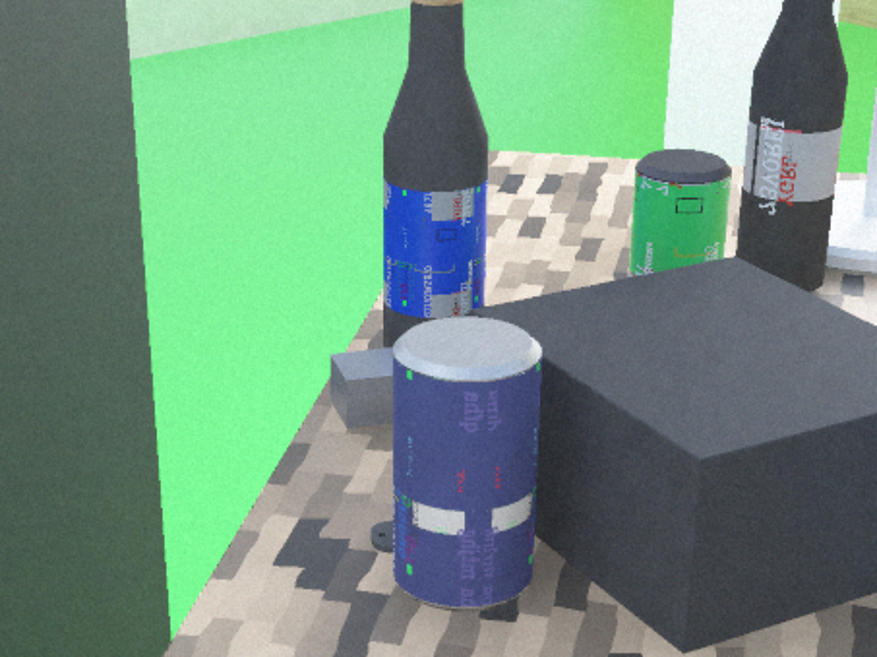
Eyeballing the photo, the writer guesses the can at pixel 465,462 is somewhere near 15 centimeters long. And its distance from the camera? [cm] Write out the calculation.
Real span ≈ 13.4 cm
Edges: (467, 316), (467, 611)
Span in the image = 611 − 316 = 295 px
Focal length ≈ 1780 px
Depth = focal length × real span / span in the image = 1780 × 13.4 / 295 = 80.9 cm
